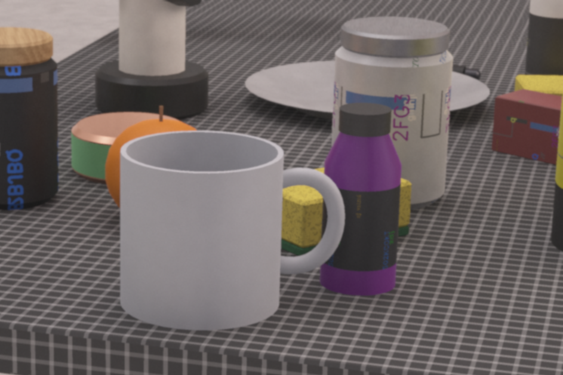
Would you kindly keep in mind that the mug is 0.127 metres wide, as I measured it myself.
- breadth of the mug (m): 0.127
